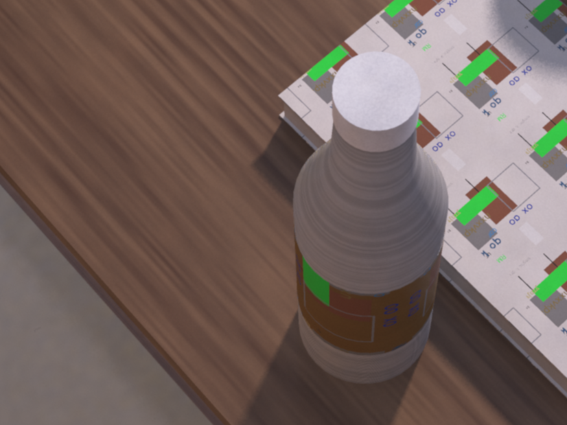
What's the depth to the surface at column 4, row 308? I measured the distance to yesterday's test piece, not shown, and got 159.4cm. About 152.5cm.
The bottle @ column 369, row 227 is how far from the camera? About 66.6cm.
